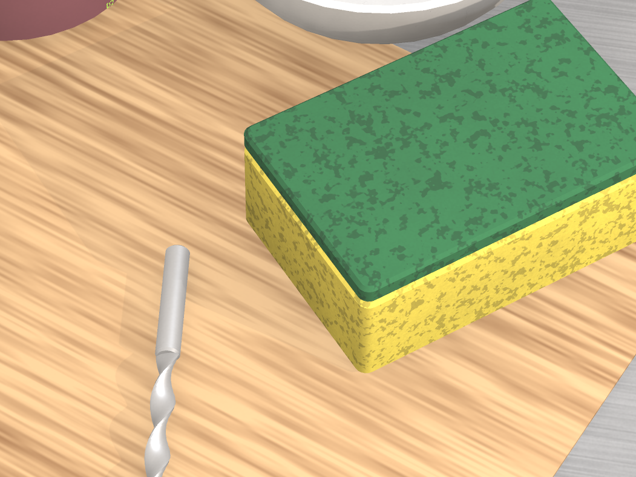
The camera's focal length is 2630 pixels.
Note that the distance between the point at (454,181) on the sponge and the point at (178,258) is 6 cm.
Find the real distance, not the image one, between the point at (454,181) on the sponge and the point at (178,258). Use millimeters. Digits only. 60
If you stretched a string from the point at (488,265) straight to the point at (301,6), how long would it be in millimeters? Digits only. 73
